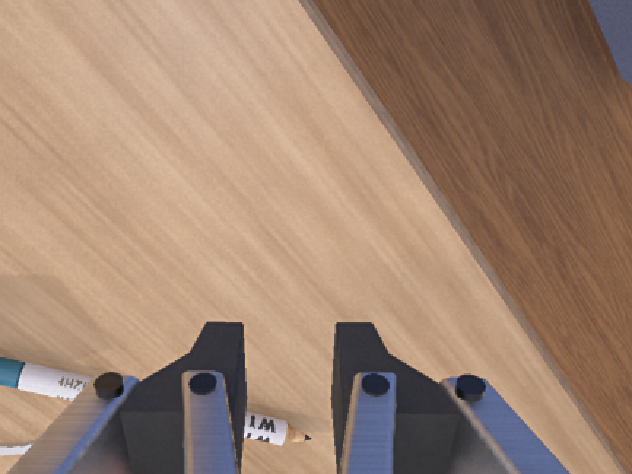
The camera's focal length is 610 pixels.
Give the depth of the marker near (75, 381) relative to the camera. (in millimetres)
Approximately 253 millimetres.

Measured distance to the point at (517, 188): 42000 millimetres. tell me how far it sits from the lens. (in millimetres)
Roughly 1127 millimetres. The 42000 millimetres figure must have the wrong number or unit.

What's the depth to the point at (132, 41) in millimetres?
Around 189 millimetres.

